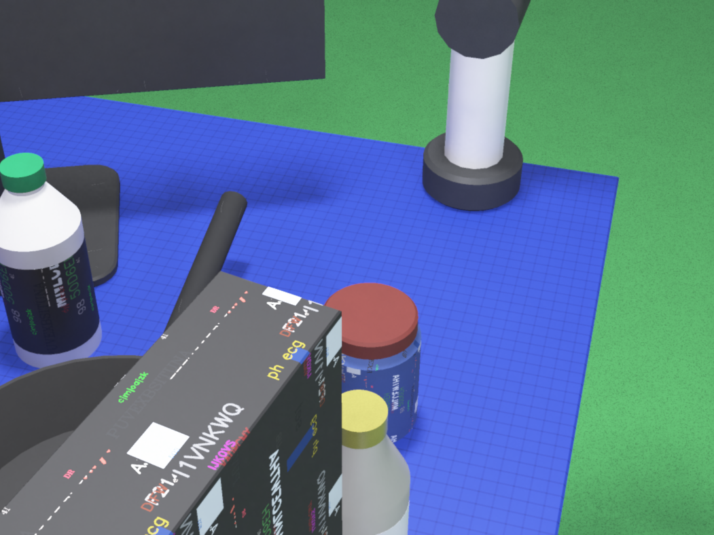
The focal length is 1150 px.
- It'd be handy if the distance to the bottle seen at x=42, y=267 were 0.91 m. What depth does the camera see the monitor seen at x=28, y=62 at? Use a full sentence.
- The distance from the camera to the monitor seen at x=28, y=62 is 0.881 m.
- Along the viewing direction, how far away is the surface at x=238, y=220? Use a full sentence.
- The z-distance from the camera to the surface at x=238, y=220 is 0.895 m.
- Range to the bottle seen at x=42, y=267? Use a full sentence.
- The bottle seen at x=42, y=267 is at a depth of 0.796 m.
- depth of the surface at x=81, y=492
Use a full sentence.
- Along the camera's viewing axis, the surface at x=81, y=492 is 0.383 m out.
